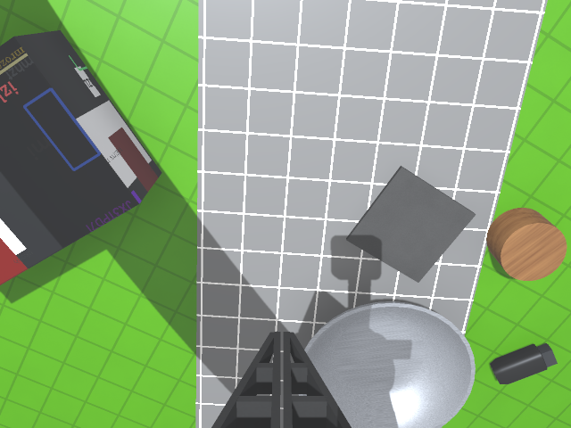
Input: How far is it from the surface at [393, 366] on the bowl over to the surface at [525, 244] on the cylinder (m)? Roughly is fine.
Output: 0.15
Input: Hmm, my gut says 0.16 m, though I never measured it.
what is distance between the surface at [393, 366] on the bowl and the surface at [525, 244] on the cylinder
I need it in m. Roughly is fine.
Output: 0.15
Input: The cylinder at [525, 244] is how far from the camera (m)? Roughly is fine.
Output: 0.35
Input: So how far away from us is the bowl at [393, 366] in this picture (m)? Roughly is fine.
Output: 0.42
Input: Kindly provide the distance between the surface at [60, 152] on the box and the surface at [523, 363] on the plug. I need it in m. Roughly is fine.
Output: 0.37
